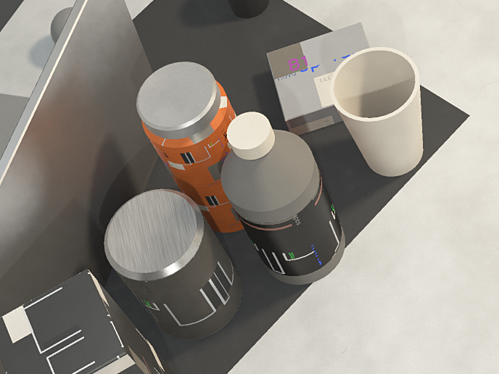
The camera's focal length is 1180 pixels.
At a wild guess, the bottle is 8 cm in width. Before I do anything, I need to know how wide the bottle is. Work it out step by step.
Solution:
Distance ≈ 82.8 cm
Edges: (239, 217), (320, 176)
Span in the image = √((320 − 239)² + (217 − 176)²) = 91 px
True span = distance × span in the image ÷ focal length = 82.8 × 91 ÷ 1180 = 6.4 cm
